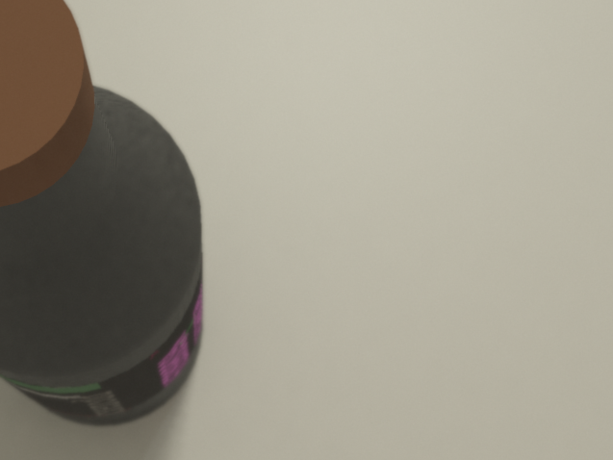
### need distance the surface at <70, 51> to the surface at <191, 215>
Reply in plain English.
~8.8 cm

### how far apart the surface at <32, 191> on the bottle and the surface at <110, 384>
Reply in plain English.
Close to 11.2 cm.

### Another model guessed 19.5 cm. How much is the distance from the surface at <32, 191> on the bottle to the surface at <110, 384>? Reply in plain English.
Estimated: 11.2 cm.

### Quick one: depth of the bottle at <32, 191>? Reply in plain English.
17.7 cm.

